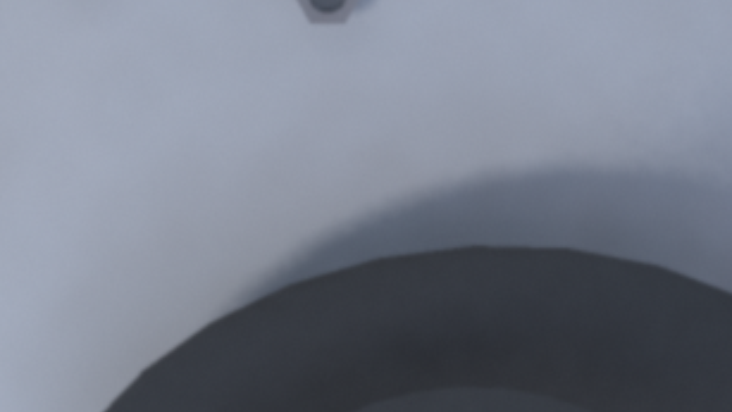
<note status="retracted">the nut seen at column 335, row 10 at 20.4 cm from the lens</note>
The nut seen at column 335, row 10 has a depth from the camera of 16.4 cm.
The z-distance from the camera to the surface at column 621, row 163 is 18.2 cm.
